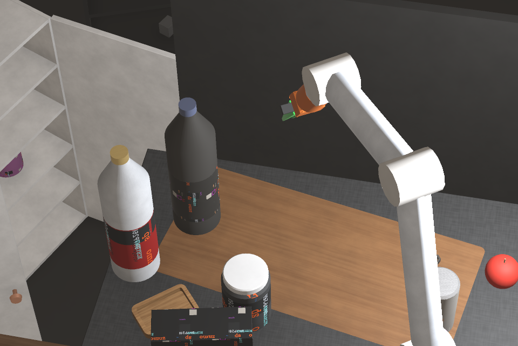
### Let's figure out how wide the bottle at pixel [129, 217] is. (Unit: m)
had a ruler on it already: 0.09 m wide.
0.09 m

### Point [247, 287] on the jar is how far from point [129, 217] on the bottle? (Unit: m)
0.24 m

